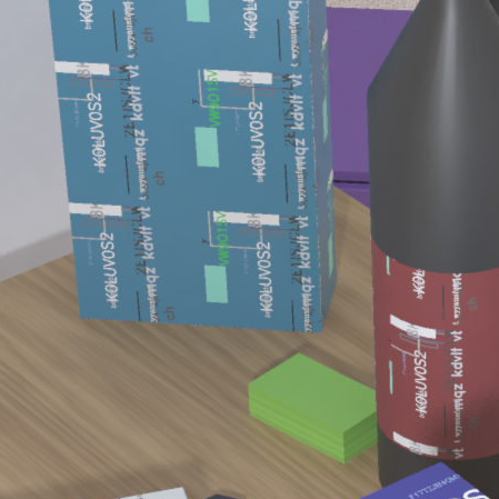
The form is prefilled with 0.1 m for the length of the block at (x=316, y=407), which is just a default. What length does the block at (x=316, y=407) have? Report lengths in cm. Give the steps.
Distance from the camera ≈ 163.6 cm
Endpoints: (261, 377), (376, 436)
Size in pixels = √((376 − 261)² + (436 − 377)²) = 129 px
Focal length ≈ 2970 px
Actual size = distance from the camera × size in pixels ÷ focal length = 163.6 × 129 ÷ 2970 = 7.1 cm
